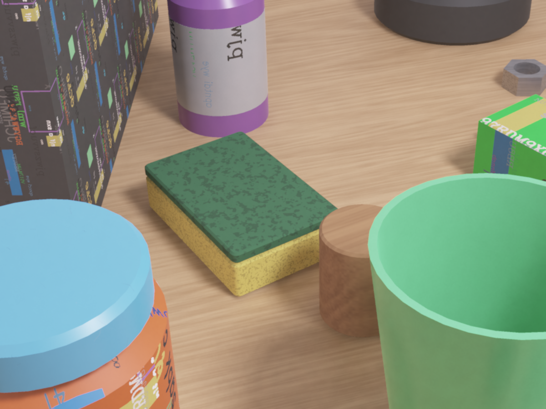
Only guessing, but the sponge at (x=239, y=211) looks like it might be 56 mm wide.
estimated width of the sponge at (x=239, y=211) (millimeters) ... 67
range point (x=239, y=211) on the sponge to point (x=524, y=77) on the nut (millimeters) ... 236
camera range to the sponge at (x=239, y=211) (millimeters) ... 468
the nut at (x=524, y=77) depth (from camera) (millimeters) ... 600
